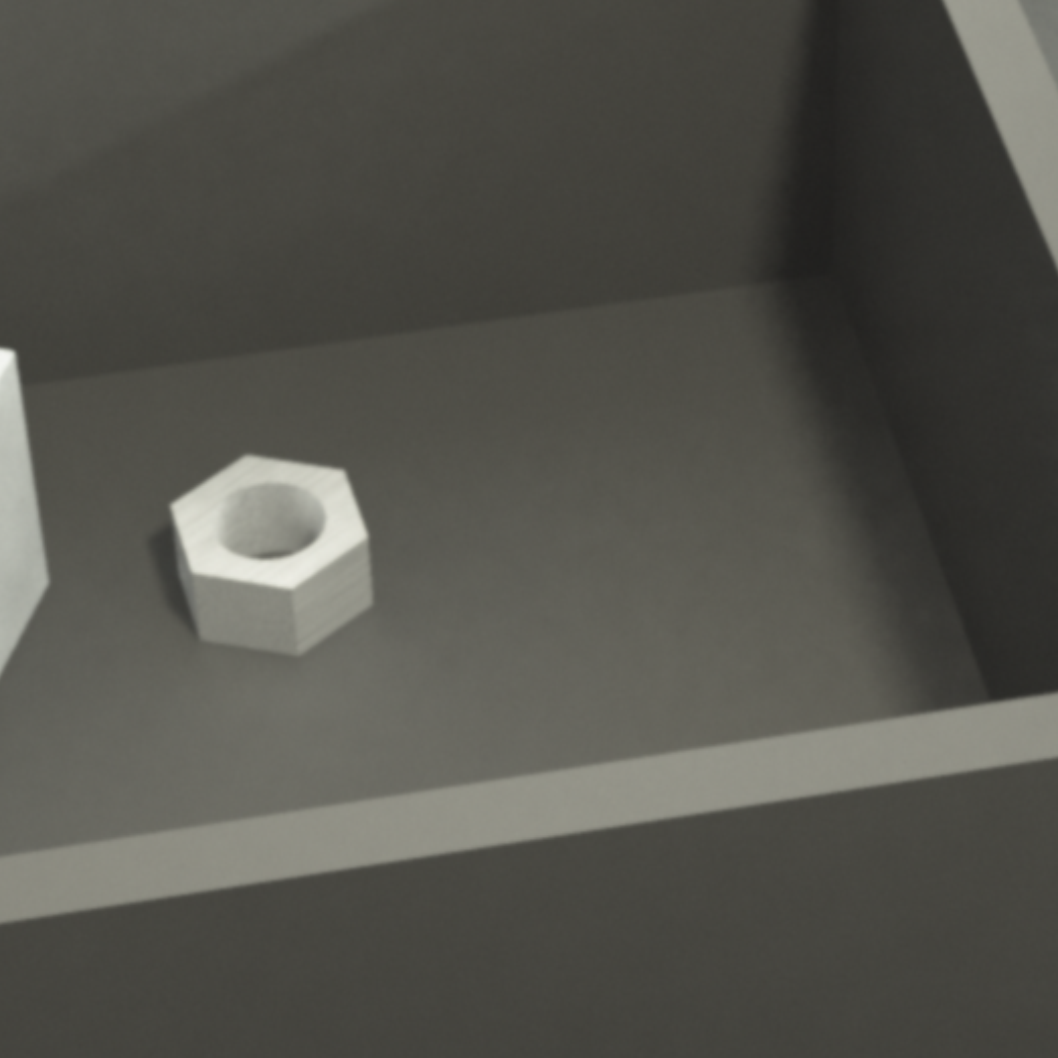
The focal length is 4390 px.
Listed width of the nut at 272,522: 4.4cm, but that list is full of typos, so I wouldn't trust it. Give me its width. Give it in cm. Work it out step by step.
Distance: about 78.5 cm
Opposite edges: (178, 566), (367, 544)
Size in pixels = sqrt((367 - 178)^2 + (566 - 544)^2) = 190 px
True size = distance * size in pixels / focal length = 78.5 * 190 / 4390 = 3.4 cm
